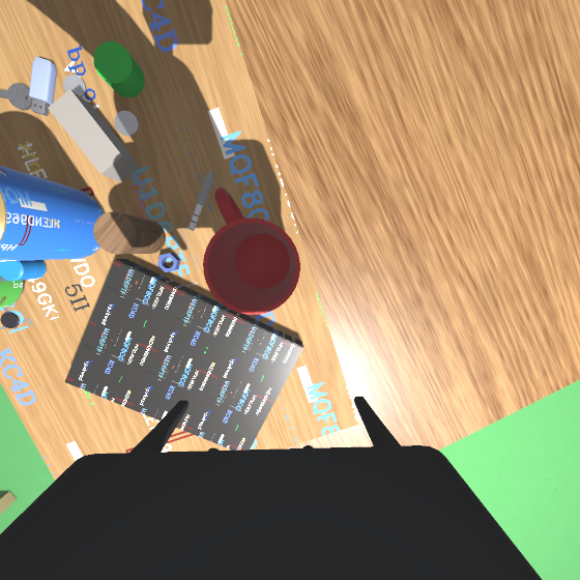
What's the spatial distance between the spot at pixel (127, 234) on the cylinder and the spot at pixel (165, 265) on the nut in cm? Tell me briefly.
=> It comes to 6.2cm.
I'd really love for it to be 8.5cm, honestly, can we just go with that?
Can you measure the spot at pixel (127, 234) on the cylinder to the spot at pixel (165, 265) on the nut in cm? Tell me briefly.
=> 6.2cm or so.
